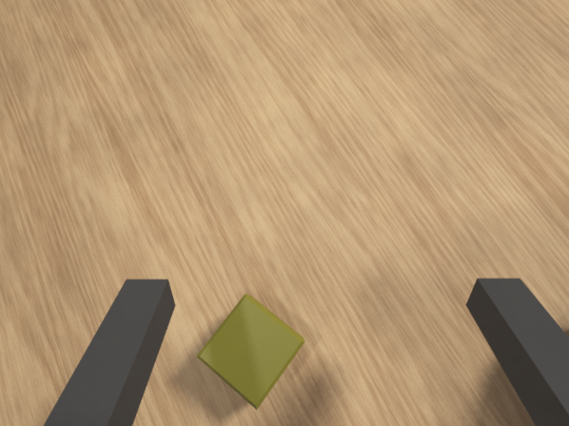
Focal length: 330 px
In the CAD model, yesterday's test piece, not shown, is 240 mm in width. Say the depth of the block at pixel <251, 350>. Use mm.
133 mm
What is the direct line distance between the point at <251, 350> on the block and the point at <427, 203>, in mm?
120 mm
